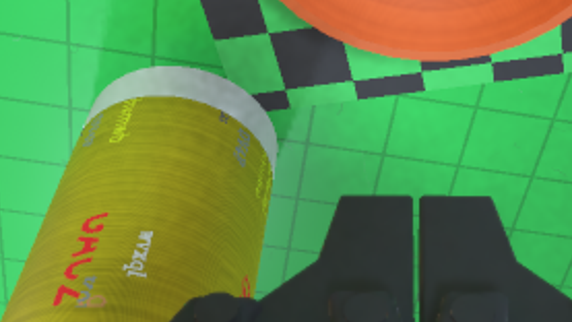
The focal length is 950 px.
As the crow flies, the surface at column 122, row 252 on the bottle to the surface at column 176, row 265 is 1.3 cm.
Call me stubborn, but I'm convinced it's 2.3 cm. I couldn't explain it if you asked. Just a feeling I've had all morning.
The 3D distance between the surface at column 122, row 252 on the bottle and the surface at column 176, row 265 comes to 1.3 cm.
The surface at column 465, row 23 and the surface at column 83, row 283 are 11.6 cm apart.
